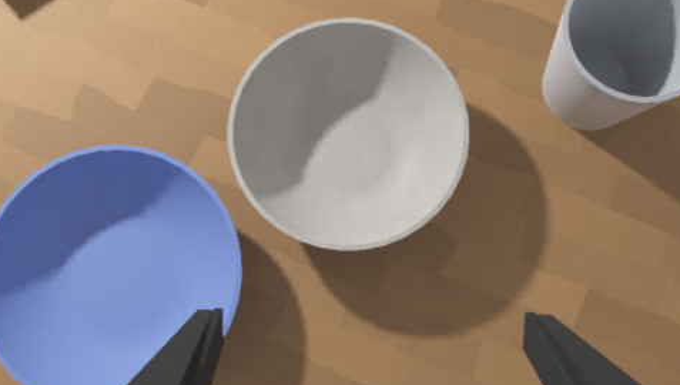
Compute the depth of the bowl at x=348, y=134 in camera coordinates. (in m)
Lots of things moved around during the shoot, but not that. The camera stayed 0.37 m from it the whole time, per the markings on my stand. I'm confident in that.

0.37 m.

